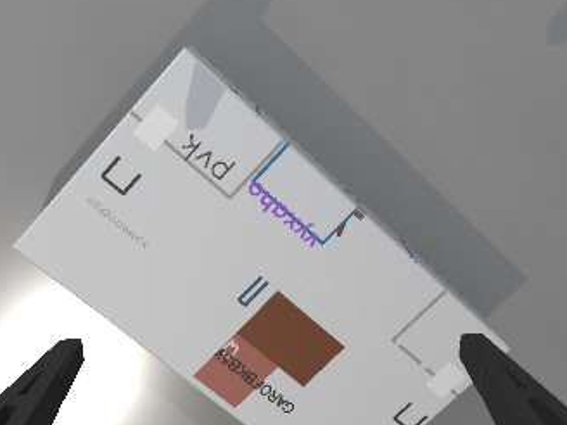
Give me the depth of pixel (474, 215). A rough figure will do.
roughly 23 cm
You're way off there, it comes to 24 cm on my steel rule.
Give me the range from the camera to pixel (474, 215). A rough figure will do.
24 cm
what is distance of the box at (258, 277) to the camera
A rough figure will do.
roughly 21 cm
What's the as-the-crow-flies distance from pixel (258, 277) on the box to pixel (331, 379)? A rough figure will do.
roughly 5 cm
